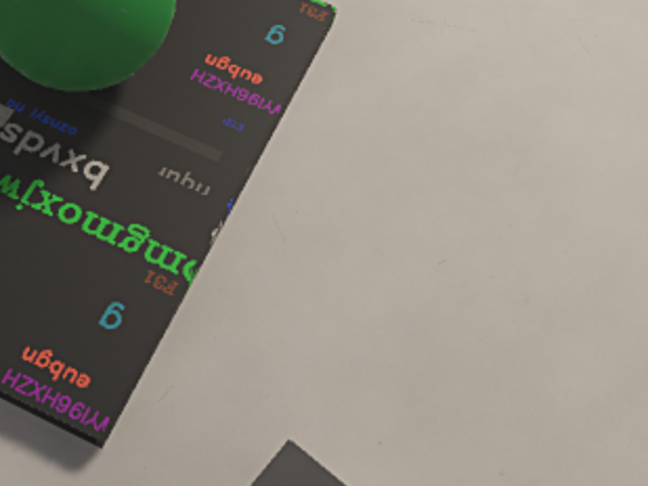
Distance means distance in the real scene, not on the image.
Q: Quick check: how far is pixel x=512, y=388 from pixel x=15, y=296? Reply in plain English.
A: Going straight from pixel x=512, y=388 to pixel x=15, y=296 covers 17.7 centimetres.
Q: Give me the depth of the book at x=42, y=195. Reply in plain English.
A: The depth of the book at x=42, y=195 is 32.1 centimetres.
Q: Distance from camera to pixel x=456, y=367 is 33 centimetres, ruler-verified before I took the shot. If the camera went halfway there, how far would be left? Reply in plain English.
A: That comes to 16.5 centimetres.
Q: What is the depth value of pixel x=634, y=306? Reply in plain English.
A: The camera sees pixel x=634, y=306 at a depth of 35.6 centimetres.
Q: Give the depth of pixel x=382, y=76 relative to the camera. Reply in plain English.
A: Along the camera's viewing axis, pixel x=382, y=76 is 38.8 centimetres out.
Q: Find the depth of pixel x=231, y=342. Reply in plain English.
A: The camera is separated from pixel x=231, y=342 by 31.7 centimetres.
